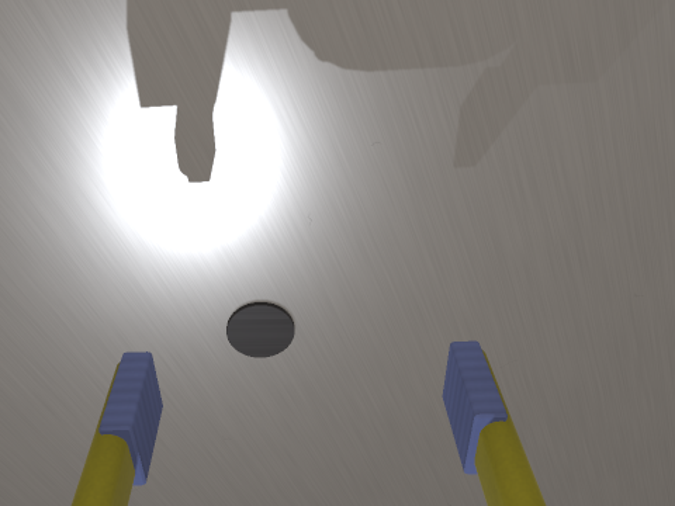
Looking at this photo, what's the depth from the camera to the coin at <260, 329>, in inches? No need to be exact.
8 inches
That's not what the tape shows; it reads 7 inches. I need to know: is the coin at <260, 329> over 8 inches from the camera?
no
